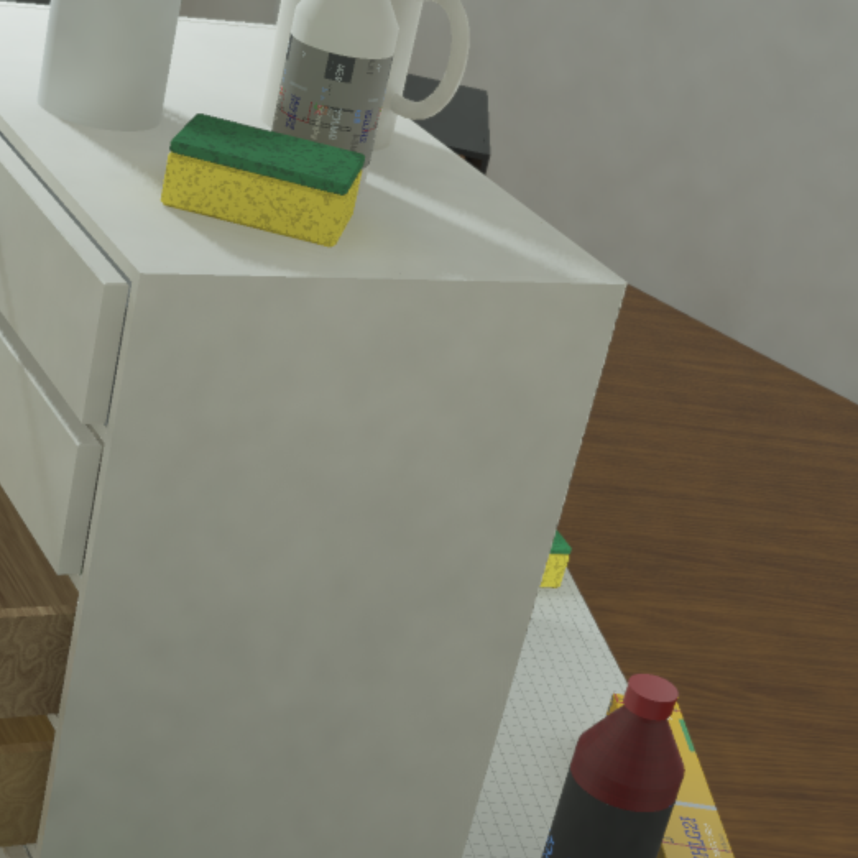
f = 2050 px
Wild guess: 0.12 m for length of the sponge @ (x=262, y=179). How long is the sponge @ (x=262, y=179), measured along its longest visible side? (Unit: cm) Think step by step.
Distance ≈ 99.1 cm
Endpoints: (168, 156), (353, 202)
Apparent size = √((353 - 168)² + (202 - 156)²) = 191 px
Real size = distance × apparent size / focal length = 99.1 × 191 / 2050 = 9.2 cm
